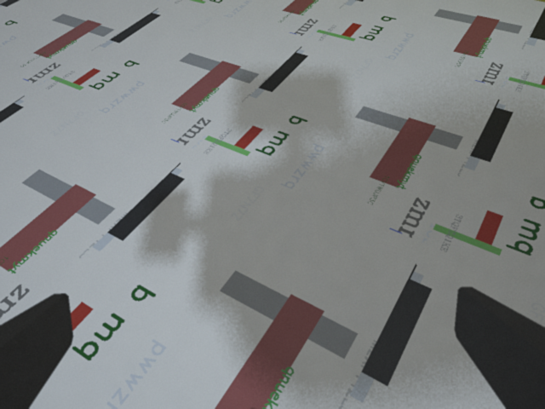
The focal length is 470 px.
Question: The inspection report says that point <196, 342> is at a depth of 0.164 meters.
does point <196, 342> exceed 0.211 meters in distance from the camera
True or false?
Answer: False.

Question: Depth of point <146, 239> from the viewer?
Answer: 0.196 meters.

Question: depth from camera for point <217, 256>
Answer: 0.188 meters.

